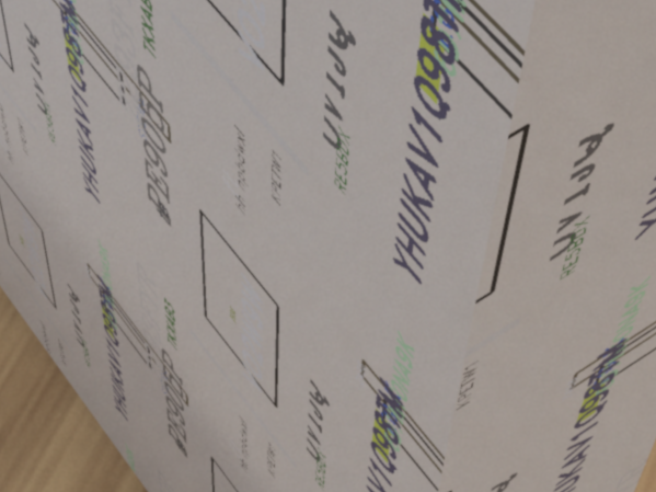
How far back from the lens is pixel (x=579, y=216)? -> 21.1 centimetres
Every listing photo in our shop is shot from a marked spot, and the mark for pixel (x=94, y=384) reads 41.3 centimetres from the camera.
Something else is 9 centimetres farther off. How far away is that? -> 50.3 centimetres
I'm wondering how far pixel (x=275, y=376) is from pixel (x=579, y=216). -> 9.2 centimetres
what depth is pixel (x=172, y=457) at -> 38.3 centimetres
